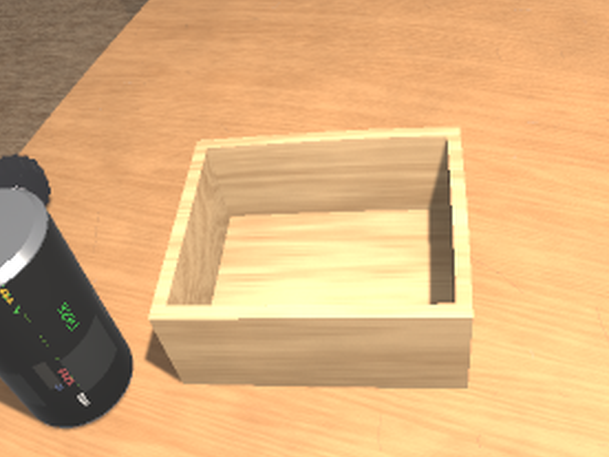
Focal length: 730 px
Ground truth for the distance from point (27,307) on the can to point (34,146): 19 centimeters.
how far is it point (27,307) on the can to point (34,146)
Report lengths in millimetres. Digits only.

190

